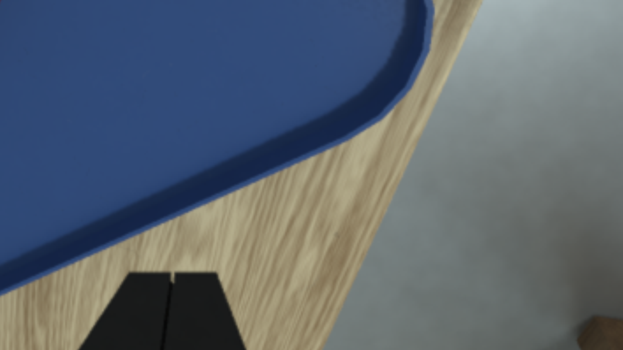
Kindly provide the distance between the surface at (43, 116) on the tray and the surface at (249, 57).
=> about 0.076 meters
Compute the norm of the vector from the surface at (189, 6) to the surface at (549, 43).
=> about 0.945 meters
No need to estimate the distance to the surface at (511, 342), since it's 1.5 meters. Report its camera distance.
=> 1.5 meters
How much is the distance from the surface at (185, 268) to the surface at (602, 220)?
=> about 1.135 meters
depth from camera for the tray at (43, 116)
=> about 0.254 meters
